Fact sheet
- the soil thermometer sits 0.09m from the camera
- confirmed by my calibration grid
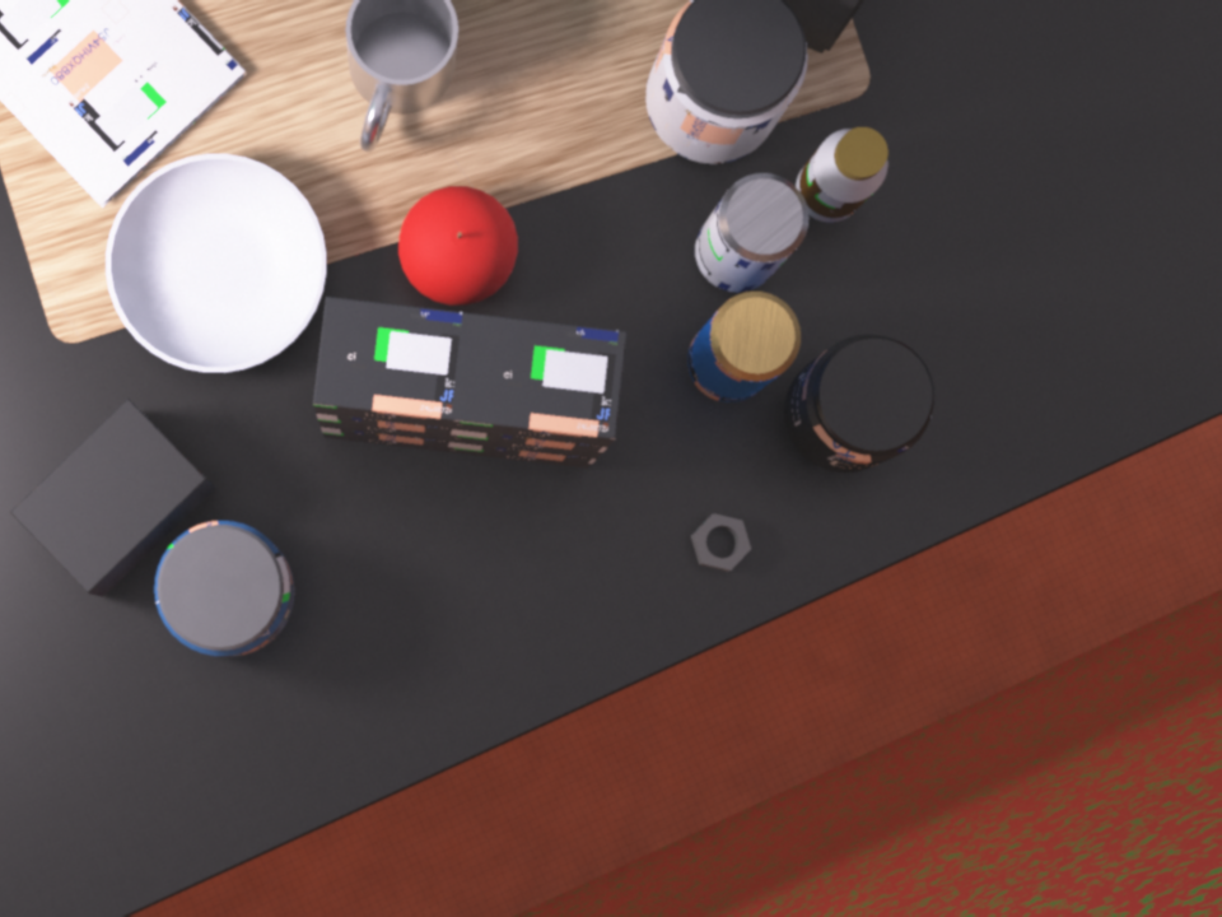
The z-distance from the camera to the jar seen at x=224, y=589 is 1.59m.
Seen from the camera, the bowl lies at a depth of 1.7m.
